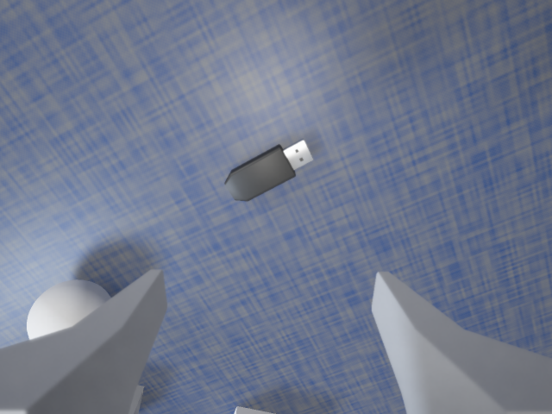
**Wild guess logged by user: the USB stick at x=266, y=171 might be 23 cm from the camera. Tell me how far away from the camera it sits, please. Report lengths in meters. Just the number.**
0.173

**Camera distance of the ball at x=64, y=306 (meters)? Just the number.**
0.174

